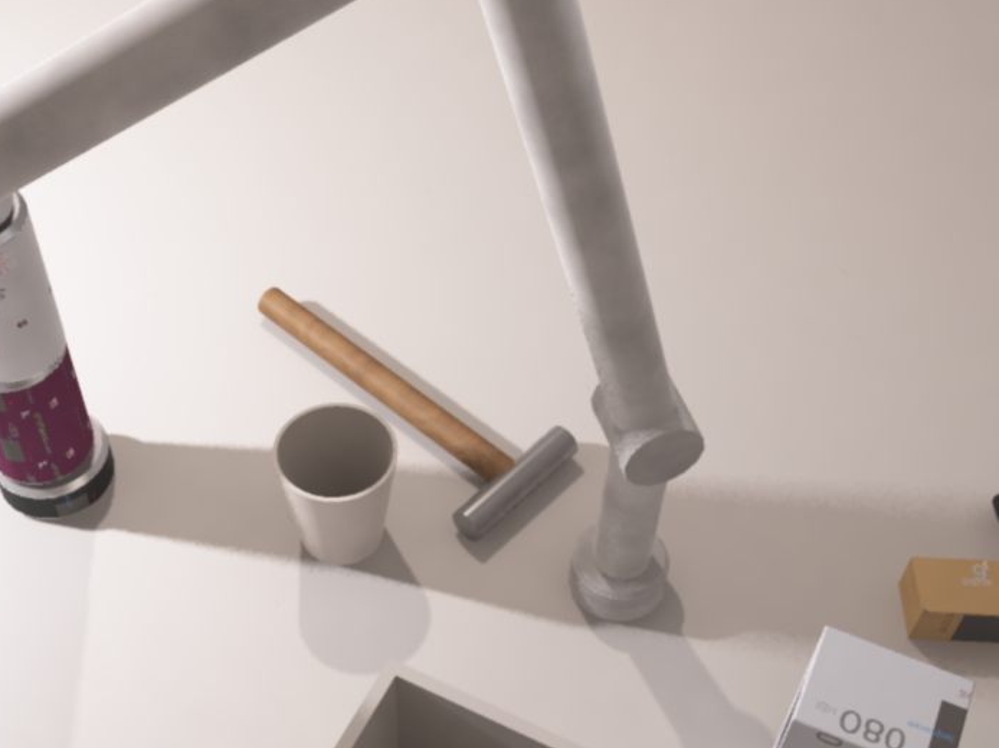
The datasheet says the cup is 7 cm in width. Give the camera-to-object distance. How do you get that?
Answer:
Actual size ≈ 7.0 cm (as stated)
Opposite edges: (288, 501), (396, 461)
Size in the image = √((396 − 288)² + (501 − 461)²) = 115 px
Focal length ≈ 1410 px
Distance = focal length × actual size / size in the image = 1410 × 7.0 / 115 = 85.8 cm
